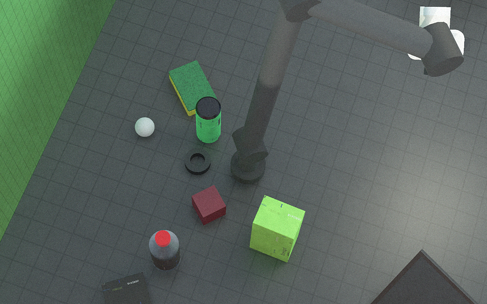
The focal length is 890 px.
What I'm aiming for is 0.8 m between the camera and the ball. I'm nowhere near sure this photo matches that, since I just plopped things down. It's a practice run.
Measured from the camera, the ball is 1.91 m away.
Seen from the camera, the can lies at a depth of 1.83 m.
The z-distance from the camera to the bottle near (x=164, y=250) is 1.73 m.
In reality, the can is 0.05 m wide.
